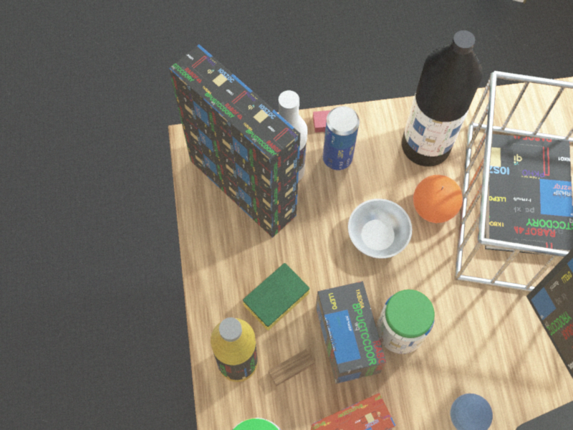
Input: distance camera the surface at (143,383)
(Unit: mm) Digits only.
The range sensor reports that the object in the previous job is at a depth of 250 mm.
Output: 1963
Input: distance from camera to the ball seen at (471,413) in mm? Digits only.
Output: 1151
